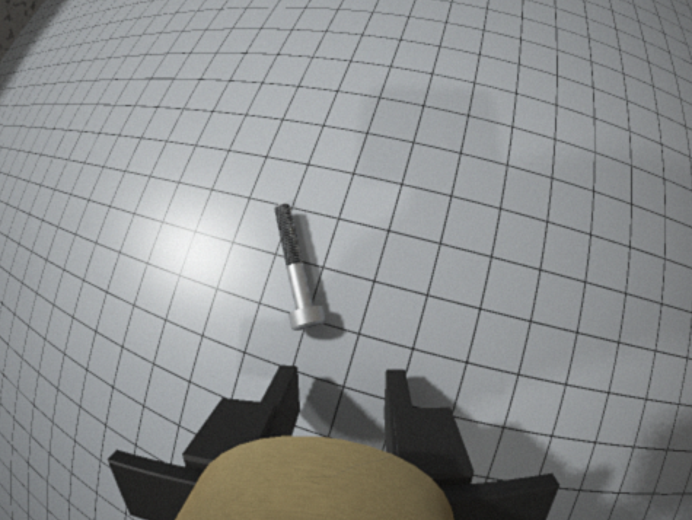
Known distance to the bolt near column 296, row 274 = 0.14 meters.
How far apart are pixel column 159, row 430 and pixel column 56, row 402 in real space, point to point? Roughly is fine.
0.08 meters

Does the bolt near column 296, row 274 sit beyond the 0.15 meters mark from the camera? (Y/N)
N

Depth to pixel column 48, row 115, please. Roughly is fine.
0.21 meters

